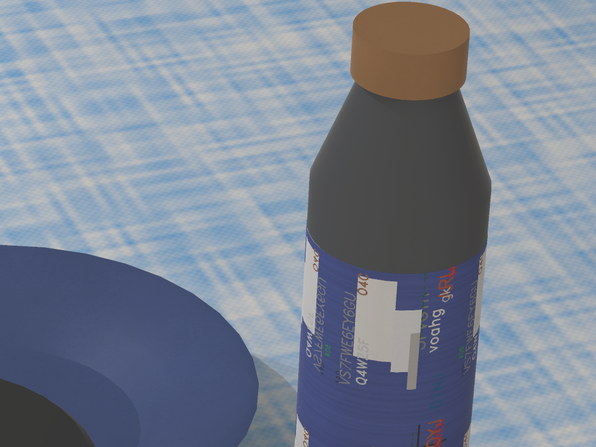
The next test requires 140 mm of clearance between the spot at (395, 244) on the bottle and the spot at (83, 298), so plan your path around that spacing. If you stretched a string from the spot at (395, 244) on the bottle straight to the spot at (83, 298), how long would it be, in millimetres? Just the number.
155

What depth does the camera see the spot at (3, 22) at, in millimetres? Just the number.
1094

